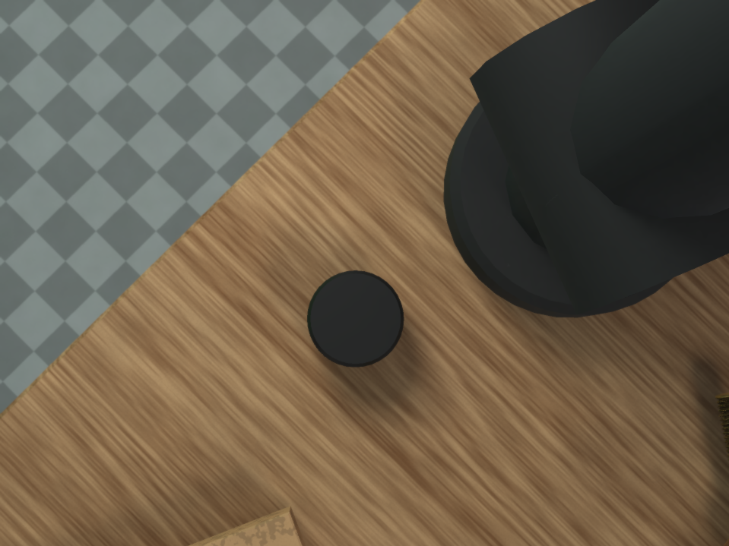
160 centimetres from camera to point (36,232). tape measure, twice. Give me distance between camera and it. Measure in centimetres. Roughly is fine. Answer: Seen from the camera, point (36,232) lies at a depth of 160 centimetres.
